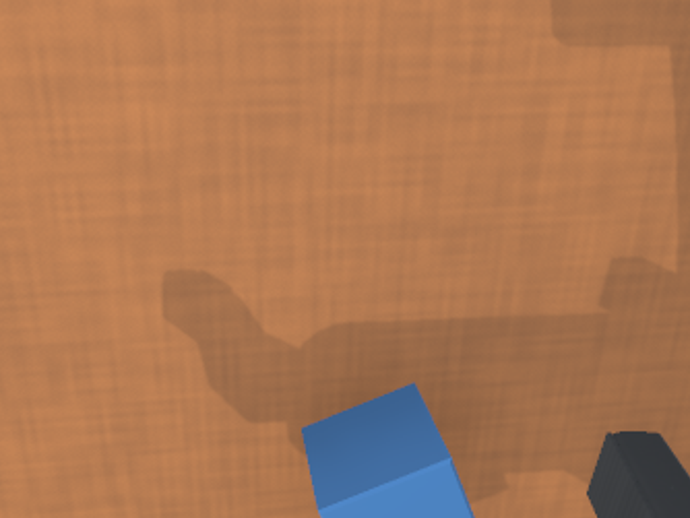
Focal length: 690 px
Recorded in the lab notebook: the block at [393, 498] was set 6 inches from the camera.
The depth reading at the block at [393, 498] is 6 inches.
